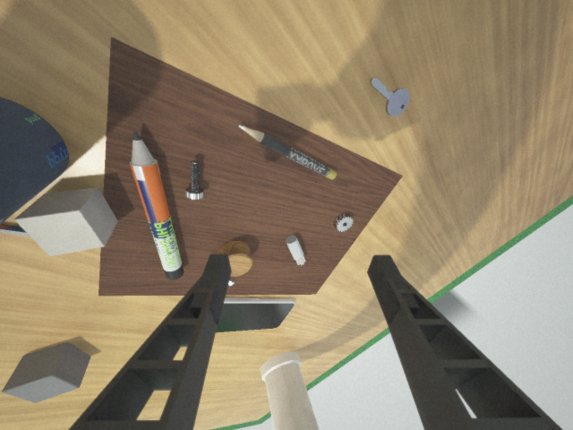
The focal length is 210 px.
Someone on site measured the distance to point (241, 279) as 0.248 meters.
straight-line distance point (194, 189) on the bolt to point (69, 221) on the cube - 0.073 meters.
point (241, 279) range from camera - 0.248 meters.
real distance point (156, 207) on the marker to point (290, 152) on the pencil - 0.109 meters.
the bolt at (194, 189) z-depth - 0.158 meters.
